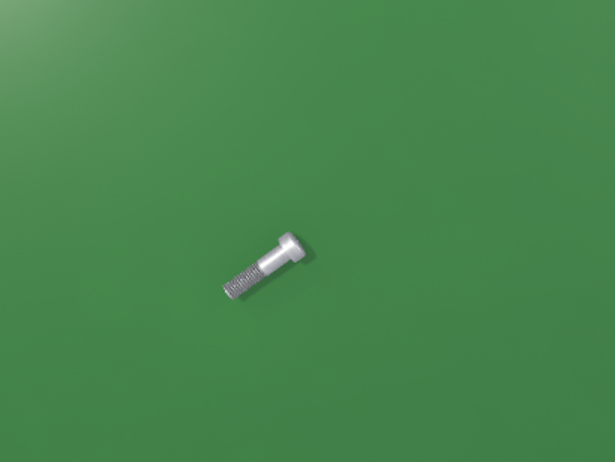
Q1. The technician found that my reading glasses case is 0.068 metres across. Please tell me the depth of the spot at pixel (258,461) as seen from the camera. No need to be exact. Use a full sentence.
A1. The distance between the lens and the spot at pixel (258,461) is 0.28 metres.

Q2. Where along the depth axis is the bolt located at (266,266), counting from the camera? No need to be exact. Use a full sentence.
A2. The range from the camera to the bolt located at (266,266) is 0.26 metres.

